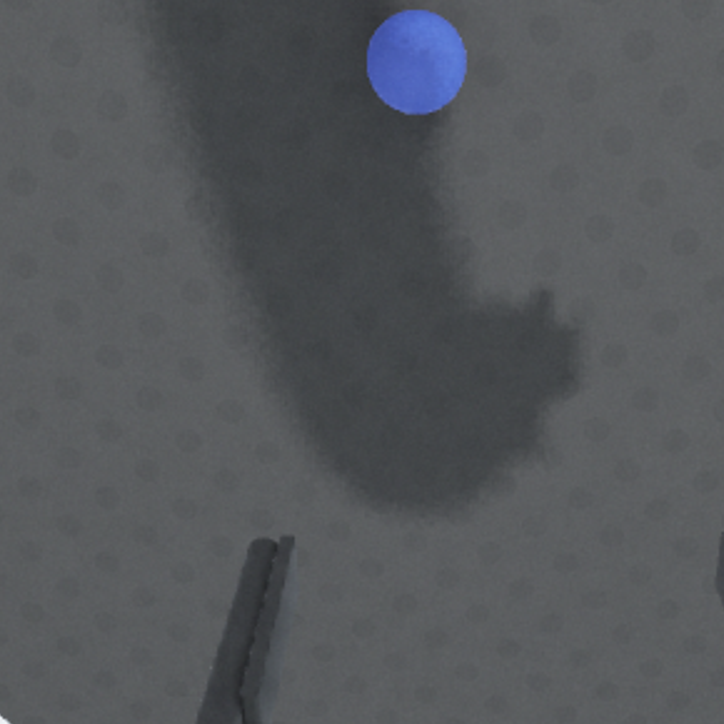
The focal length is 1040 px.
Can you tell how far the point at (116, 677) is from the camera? ~58.5 cm
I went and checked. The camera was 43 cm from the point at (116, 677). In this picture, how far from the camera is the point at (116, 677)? 43 cm
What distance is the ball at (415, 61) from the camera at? ~29.2 cm
